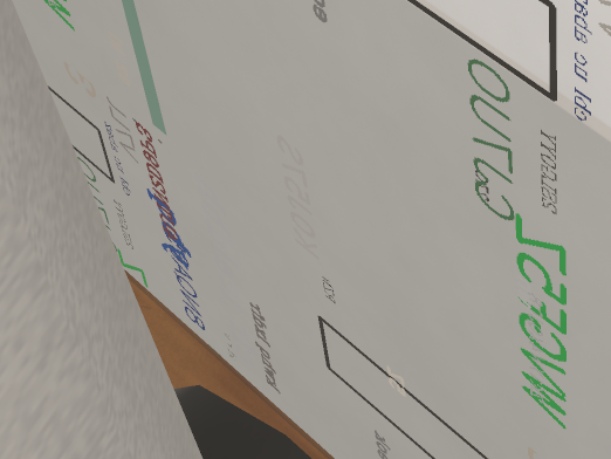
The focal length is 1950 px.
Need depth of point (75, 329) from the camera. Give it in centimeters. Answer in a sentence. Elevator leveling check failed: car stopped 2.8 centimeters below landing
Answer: Along the camera's viewing axis, point (75, 329) is 15.6 cm out.
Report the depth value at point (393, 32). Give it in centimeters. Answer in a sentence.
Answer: The distance between the lens and point (393, 32) is 73.1 cm.
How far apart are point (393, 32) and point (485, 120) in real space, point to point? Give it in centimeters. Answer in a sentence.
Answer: The straight-line distance between point (393, 32) and point (485, 120) is 4.9 cm.
